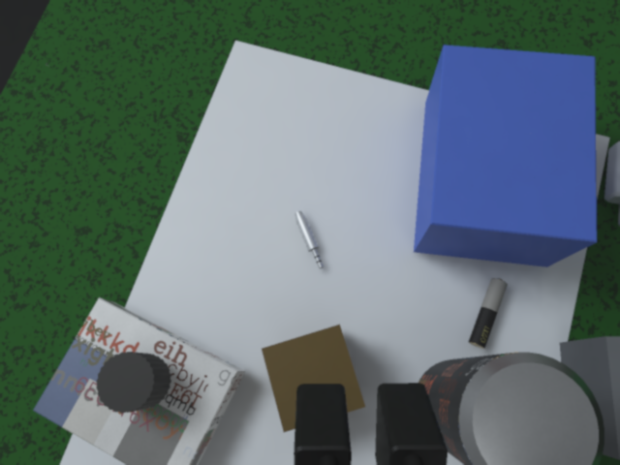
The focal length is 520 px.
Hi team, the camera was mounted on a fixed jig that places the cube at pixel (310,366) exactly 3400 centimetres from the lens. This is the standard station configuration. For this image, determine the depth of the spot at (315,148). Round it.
37 centimetres

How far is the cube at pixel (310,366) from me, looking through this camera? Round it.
Roughly 29 centimetres. The 3400 centimetres figure must have the wrong number or unit.

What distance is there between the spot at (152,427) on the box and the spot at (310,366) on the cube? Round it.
10 centimetres

